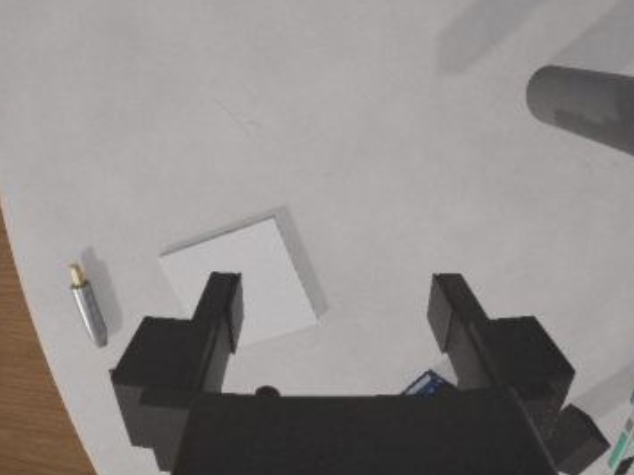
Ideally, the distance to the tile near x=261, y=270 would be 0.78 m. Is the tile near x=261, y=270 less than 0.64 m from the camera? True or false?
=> true
